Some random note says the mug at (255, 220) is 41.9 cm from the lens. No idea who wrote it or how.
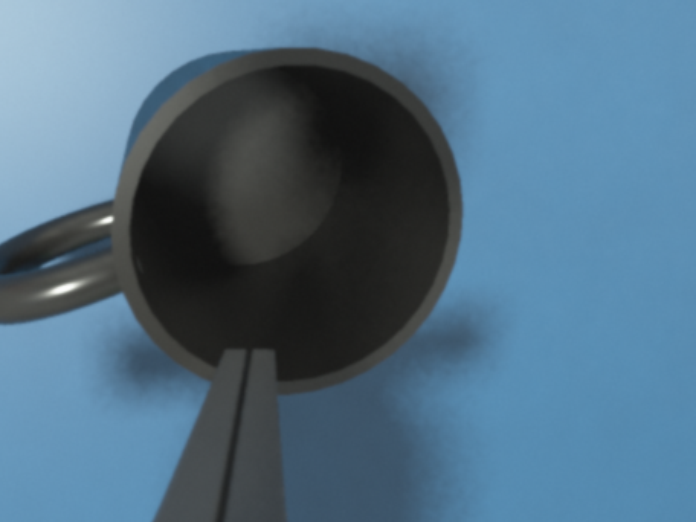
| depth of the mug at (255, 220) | 19.2 cm |
